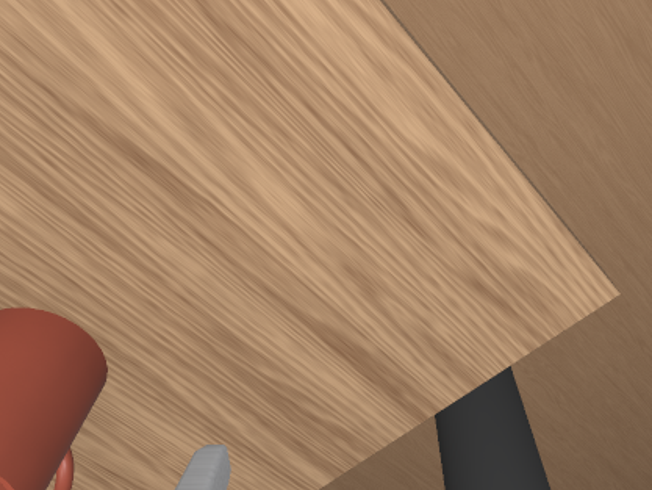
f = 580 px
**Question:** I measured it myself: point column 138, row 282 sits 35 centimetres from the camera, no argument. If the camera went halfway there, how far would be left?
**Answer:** 17.5 centimetres

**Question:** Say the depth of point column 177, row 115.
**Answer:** 29.9 centimetres

